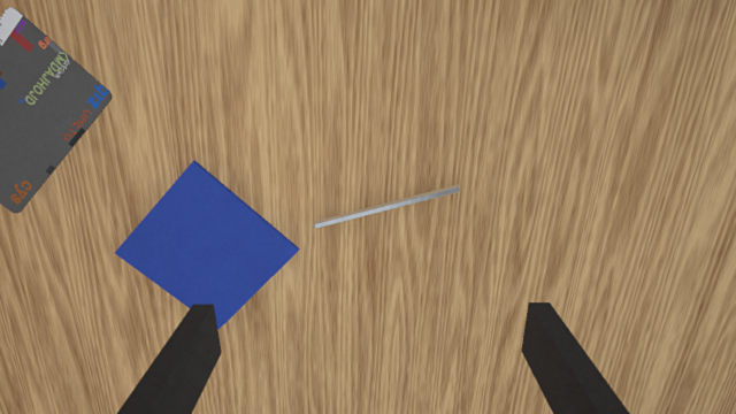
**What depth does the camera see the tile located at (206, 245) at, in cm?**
21.7

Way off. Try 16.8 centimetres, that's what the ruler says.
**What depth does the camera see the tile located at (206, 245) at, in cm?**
16.8

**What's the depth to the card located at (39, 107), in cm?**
15.1

